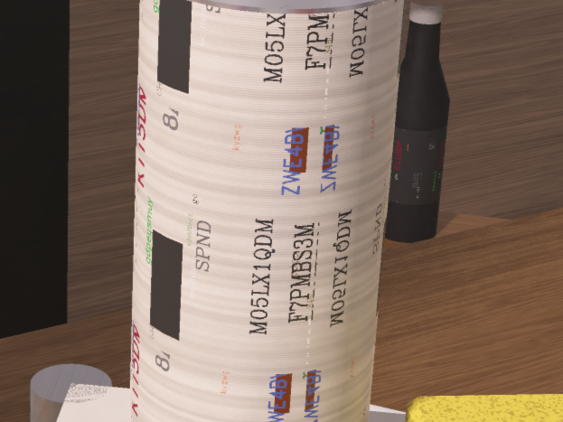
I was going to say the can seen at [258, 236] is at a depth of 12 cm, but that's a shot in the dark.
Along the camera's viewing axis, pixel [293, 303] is 37.7 cm out.
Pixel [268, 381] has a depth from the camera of 38.3 cm.
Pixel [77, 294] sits 296.5 cm from the camera.
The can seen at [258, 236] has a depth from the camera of 37 cm.
